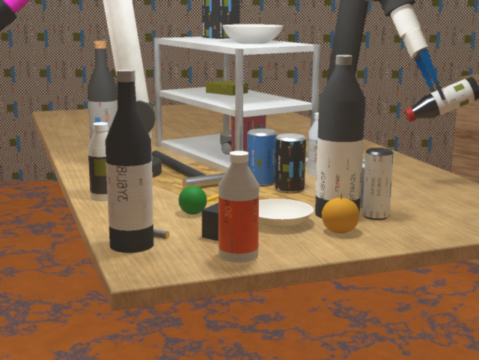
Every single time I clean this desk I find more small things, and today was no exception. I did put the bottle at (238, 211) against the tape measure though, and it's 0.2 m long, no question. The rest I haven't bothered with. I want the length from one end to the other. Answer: 0.2 m
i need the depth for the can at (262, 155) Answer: 1.741 m
